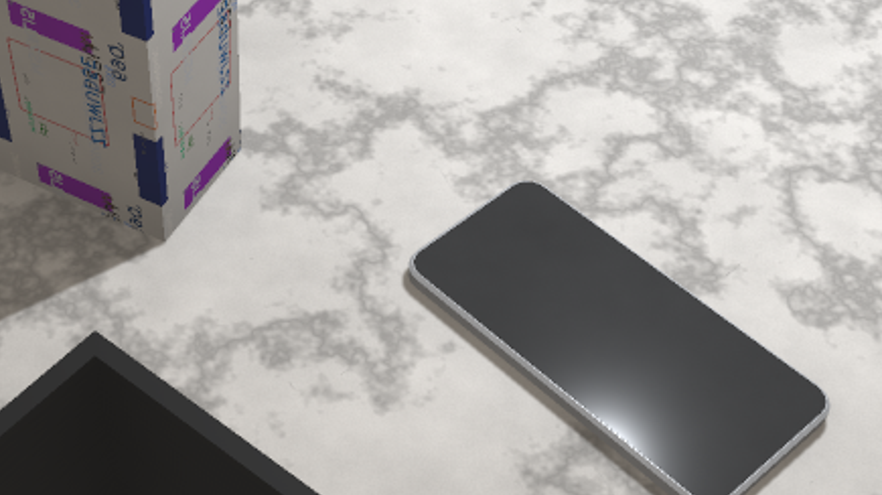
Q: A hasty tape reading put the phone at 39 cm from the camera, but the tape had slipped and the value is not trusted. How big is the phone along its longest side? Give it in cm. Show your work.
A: Distance: about 56.9 cm
Edges: (469, 215), (775, 466)
Size in pixels = sqrt((775 - 469)^2 + (466 - 215)^2) = 396 px
Focal length: about 1470 px
Actual size = distance * size in pixels / focal length = 56.9 * 396 / 1470 = 15.3 cm
